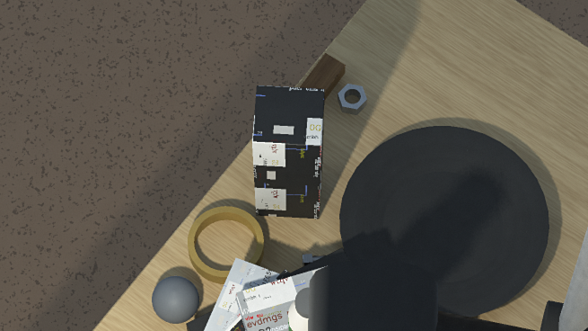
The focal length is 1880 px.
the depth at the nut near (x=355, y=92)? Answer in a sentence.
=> Its depth is about 2.34 m.
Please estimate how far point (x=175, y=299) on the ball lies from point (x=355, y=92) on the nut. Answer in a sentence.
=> The distance is about 0.37 m.
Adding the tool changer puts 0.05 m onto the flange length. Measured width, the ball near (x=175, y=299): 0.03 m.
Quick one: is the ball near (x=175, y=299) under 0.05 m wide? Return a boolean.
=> True
